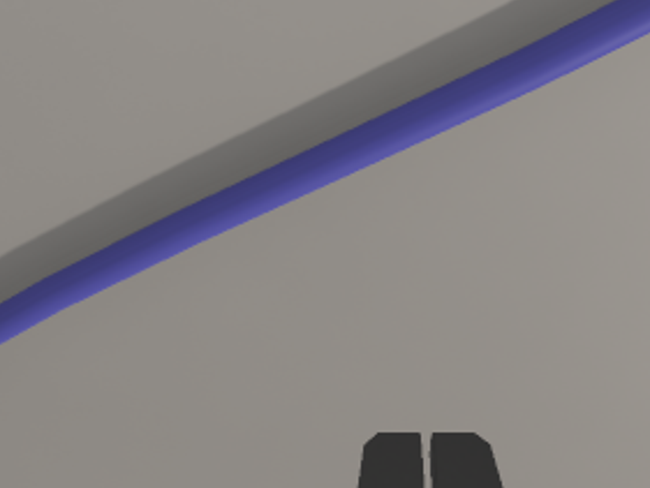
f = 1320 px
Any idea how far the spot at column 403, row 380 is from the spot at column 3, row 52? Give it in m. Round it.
0.08 metres.
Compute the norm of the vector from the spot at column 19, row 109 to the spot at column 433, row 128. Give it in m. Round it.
0.05 metres.
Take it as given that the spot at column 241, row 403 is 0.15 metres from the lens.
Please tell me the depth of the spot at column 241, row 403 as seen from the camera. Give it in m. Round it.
0.15 metres.
